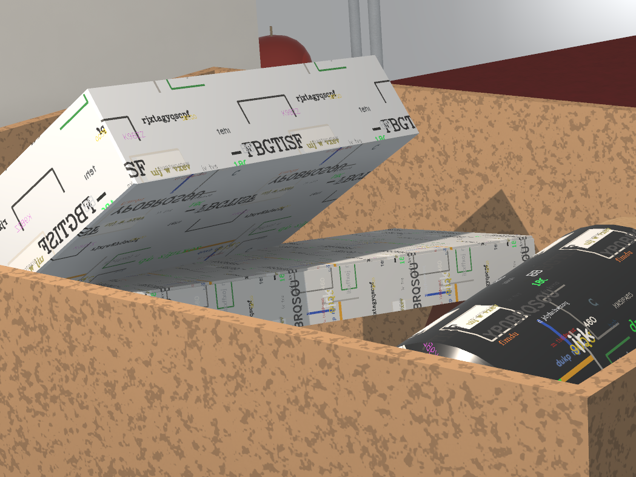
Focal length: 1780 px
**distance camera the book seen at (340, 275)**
The scene depth at the book seen at (340, 275) is 27 inches.

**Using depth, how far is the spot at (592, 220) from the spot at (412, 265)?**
In the real scene, the spot at (592, 220) and the spot at (412, 265) are separated by 5.1 inches, point to point.

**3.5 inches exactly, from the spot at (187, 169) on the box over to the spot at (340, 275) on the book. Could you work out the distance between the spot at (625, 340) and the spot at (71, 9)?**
From the spot at (625, 340) to the spot at (71, 9) it is 42.5 inches.

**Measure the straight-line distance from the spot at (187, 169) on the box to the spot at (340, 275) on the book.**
The 3D distance between the spot at (187, 169) on the box and the spot at (340, 275) on the book comes to 3.5 inches.

